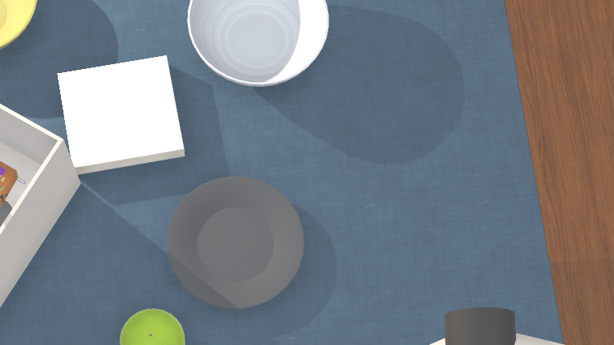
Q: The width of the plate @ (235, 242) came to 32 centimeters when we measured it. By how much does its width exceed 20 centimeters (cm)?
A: 12 centimeters
